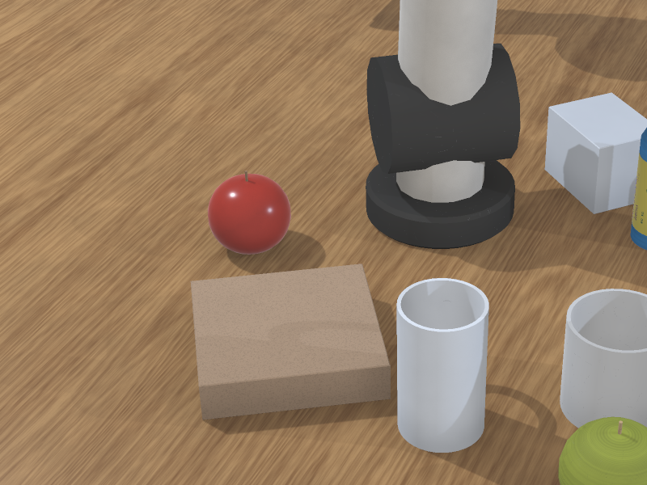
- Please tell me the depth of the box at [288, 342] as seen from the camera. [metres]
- 1.072 m
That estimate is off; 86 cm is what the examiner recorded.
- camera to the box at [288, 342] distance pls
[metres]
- 0.86 m
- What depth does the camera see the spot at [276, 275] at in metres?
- 0.925 m
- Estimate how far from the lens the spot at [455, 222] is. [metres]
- 0.98 m
